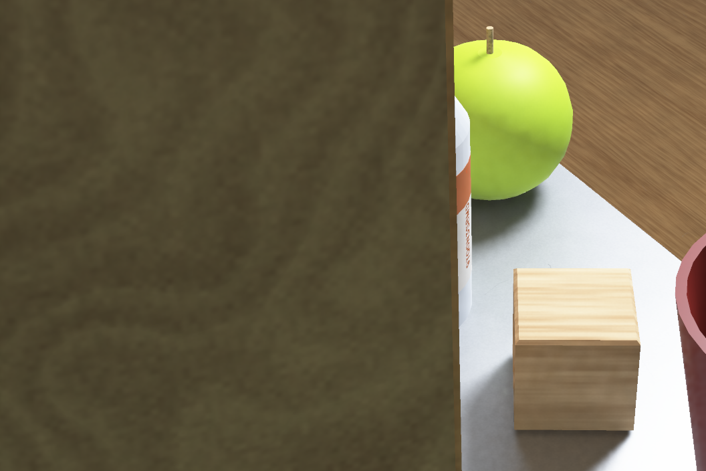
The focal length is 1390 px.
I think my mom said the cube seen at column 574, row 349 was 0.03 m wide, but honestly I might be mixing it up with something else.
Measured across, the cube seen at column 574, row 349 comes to 0.04 m.
